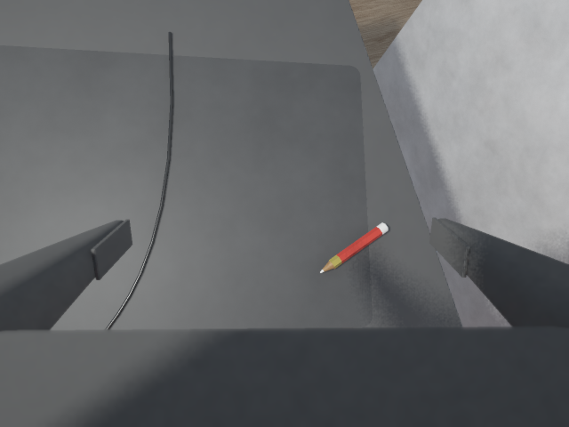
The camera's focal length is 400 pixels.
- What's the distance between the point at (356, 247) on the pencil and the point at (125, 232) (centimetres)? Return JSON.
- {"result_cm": 30.5}
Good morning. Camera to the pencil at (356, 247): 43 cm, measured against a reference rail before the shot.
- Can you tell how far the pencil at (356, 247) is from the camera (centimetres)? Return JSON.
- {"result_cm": 43}
